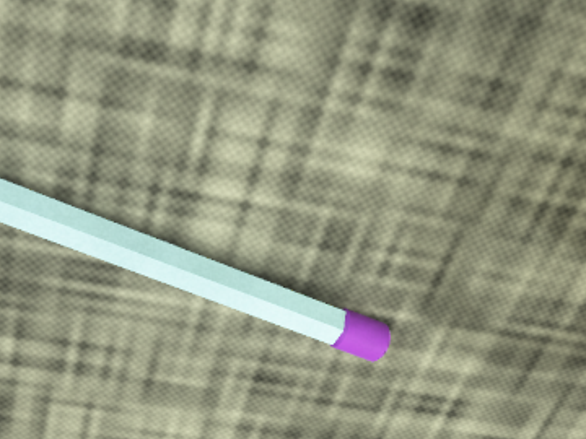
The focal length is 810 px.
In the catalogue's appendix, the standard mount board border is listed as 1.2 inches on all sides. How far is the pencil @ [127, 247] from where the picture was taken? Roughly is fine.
6 inches

